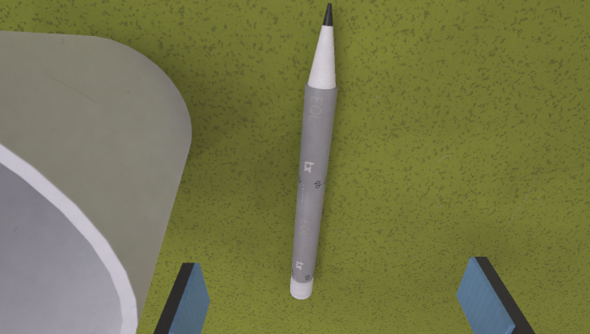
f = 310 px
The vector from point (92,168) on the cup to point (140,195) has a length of 0.014m.
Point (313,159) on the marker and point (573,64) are 0.104m apart.
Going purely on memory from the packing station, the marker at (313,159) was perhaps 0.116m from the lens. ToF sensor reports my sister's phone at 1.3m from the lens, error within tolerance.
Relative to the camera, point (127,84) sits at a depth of 0.09m.
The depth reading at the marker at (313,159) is 0.124m.
